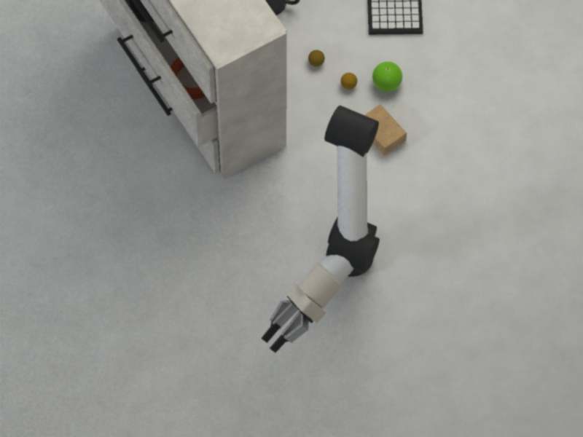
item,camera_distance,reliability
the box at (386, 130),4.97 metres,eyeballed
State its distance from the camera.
about 5.25 metres
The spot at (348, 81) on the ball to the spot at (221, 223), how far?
about 0.46 metres
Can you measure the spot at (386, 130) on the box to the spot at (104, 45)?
about 0.71 metres
